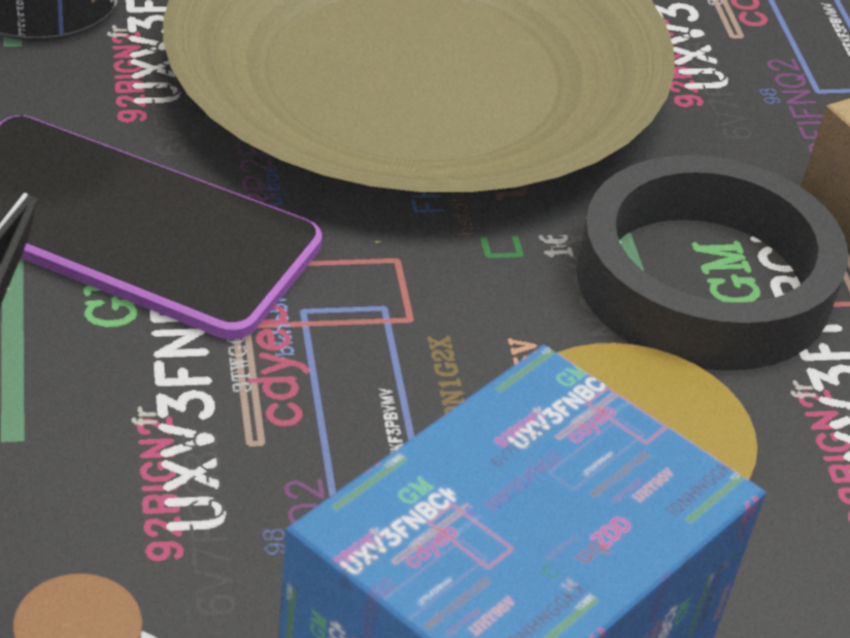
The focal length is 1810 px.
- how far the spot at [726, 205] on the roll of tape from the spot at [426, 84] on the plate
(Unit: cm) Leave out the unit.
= 14.2
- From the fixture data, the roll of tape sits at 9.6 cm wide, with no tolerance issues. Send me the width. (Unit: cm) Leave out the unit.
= 9.6
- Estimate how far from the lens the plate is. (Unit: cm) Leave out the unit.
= 78
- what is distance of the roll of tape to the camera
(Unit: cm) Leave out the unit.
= 72
